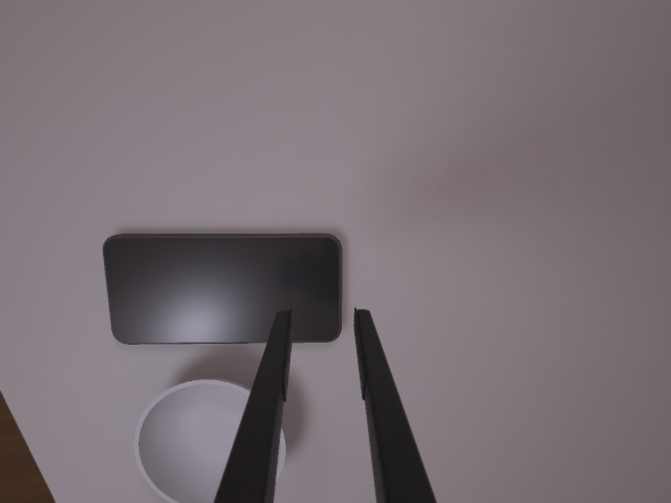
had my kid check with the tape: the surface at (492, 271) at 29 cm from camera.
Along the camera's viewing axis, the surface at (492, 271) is 29 cm out.
